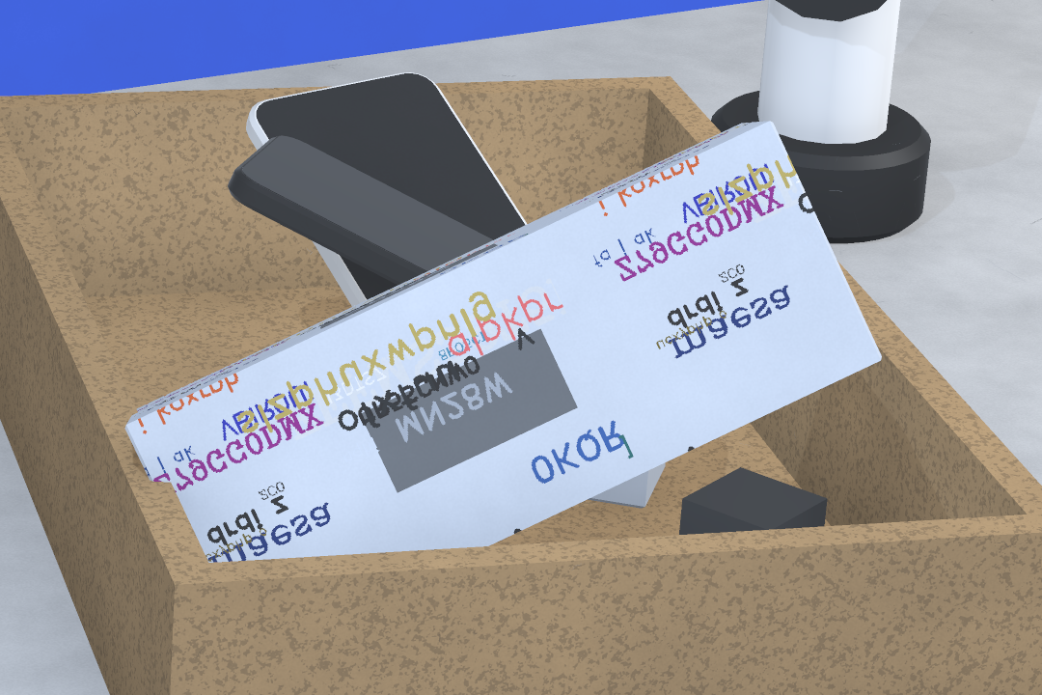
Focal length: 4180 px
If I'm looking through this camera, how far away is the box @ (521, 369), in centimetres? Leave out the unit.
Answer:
116.8
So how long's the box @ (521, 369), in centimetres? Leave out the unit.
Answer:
19.5
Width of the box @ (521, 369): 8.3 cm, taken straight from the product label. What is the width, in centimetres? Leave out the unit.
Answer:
8.3
